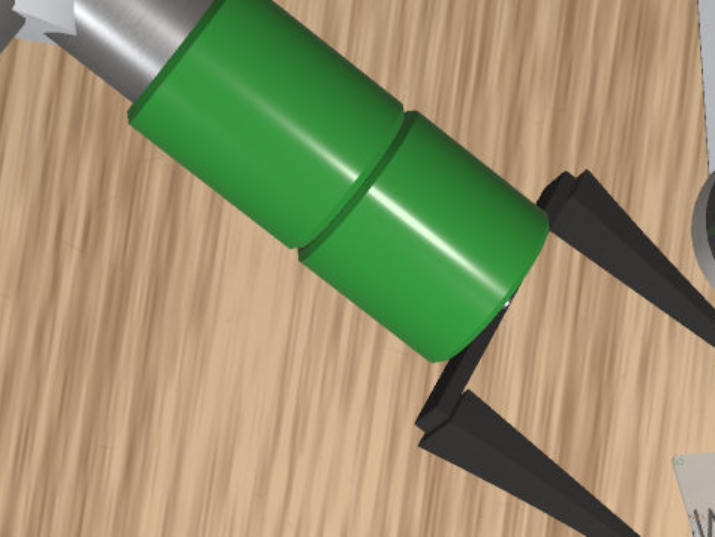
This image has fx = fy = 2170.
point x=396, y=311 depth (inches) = 29
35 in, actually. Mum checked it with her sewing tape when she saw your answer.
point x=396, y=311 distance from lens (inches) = 35
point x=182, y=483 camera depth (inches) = 43
